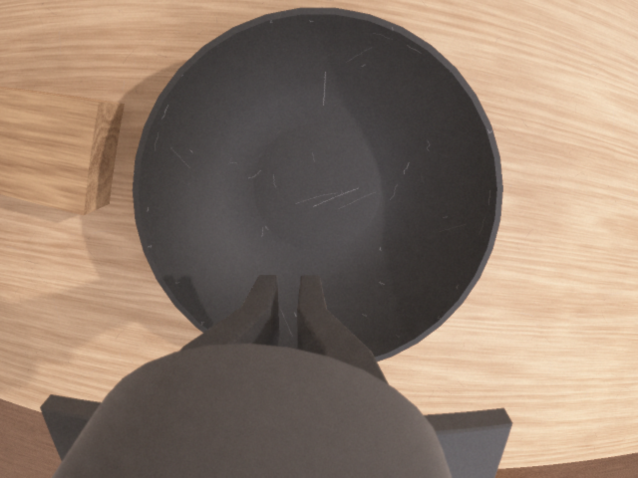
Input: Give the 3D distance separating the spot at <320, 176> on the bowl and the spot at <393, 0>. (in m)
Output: 0.1 m.
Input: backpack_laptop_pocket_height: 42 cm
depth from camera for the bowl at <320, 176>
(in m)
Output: 0.215 m.
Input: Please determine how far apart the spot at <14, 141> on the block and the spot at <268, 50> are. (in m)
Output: 0.139 m.
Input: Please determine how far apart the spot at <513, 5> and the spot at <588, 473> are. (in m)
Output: 1.848 m.
